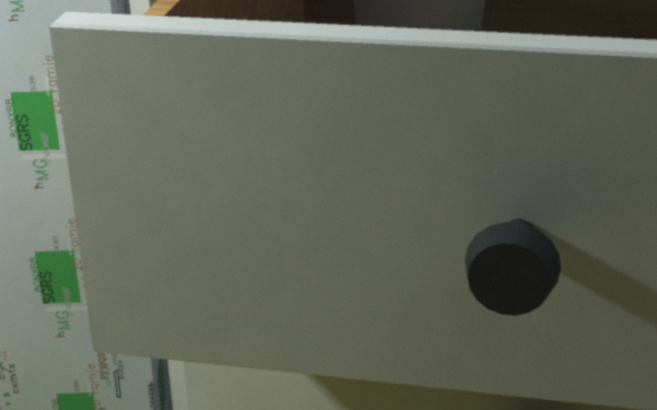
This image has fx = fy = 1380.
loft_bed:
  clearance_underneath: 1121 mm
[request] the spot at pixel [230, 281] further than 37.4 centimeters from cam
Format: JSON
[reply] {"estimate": true}
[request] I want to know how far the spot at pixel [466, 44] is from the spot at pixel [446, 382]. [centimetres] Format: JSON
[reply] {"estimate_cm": 11.7}
